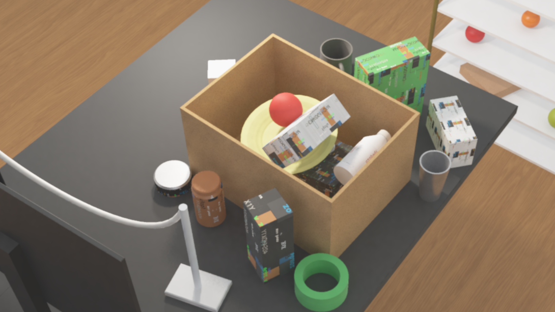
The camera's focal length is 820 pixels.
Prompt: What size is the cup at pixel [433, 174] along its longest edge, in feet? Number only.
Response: 0.4

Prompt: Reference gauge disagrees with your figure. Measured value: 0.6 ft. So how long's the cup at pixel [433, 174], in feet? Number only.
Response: 0.6

